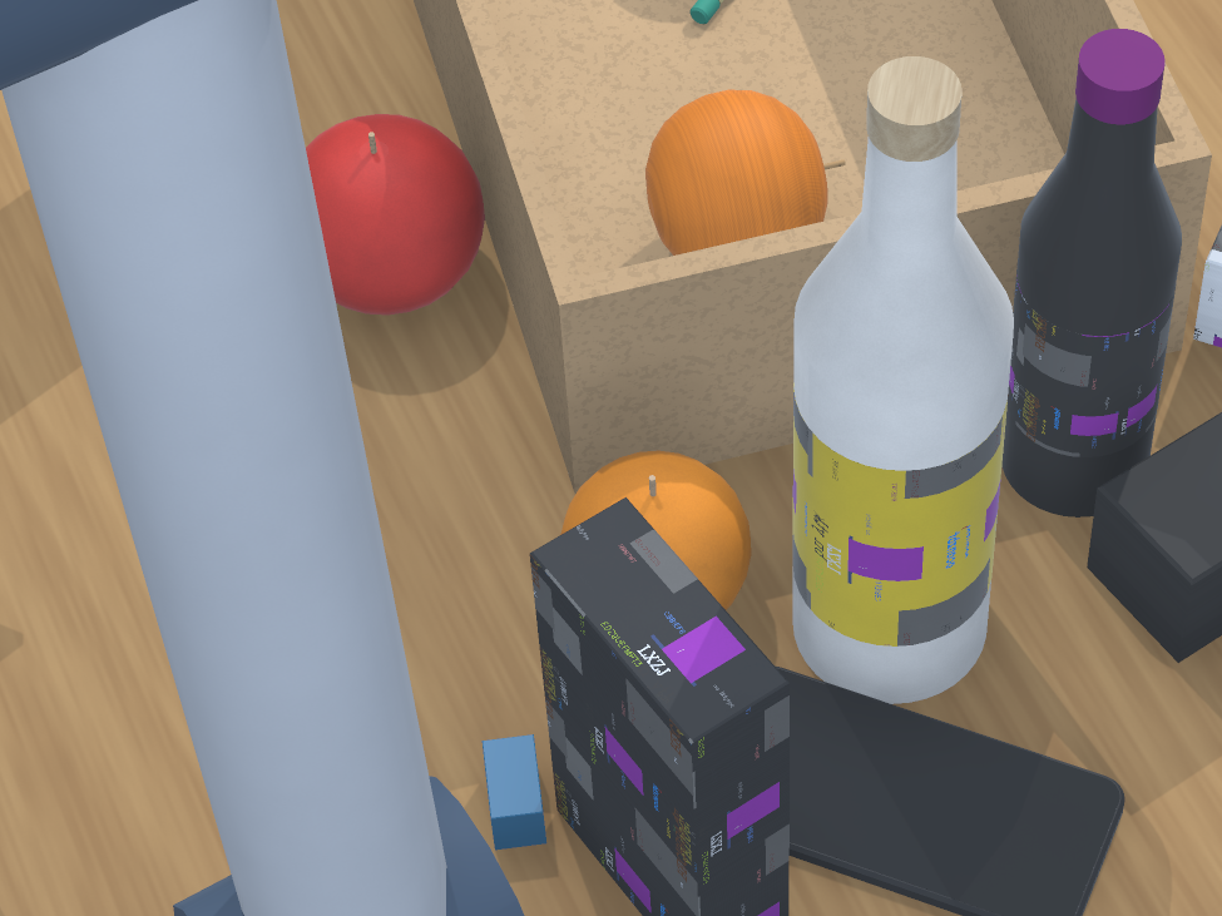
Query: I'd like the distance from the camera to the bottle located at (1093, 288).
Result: 120.7 centimetres
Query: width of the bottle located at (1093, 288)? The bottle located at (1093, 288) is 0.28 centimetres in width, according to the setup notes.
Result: I think there's been a mix-up: it looks like 5.9 centimetres, not 0.28 centimetres.
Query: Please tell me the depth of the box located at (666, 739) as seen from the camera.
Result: 108 centimetres
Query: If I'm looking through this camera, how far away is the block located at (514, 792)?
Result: 121.8 centimetres
